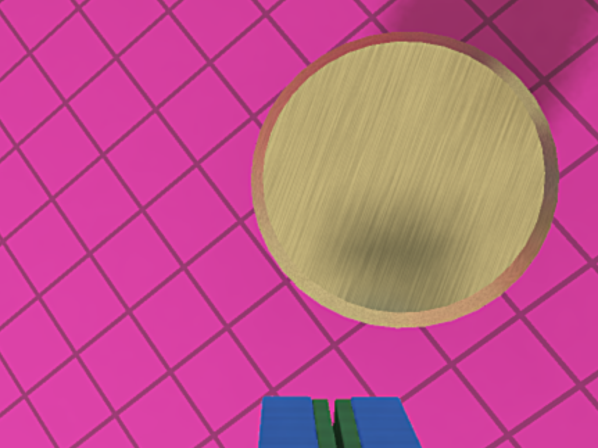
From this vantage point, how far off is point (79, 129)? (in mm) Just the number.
278

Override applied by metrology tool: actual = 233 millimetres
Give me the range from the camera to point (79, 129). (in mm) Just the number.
233

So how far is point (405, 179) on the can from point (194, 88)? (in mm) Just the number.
129

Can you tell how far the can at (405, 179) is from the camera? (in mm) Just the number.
122

